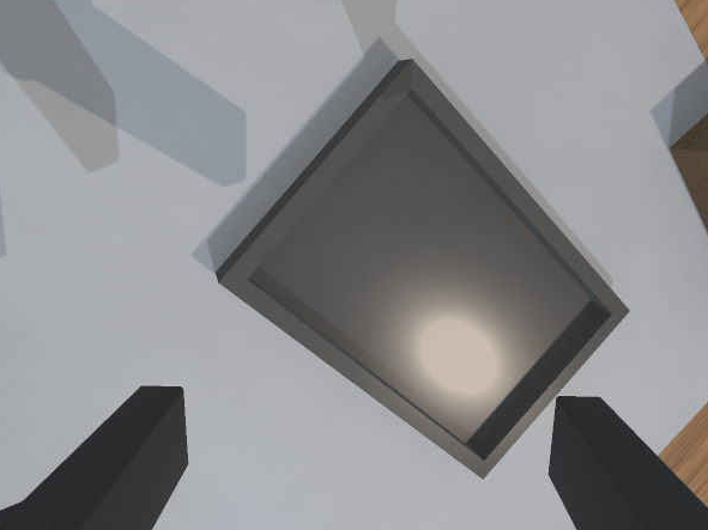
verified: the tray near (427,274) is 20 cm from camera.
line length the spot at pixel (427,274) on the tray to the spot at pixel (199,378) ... 8.5 cm.
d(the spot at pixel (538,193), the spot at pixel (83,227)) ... 15.3 cm.
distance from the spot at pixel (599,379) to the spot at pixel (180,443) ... 18.9 cm.
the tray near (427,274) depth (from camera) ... 20 cm.
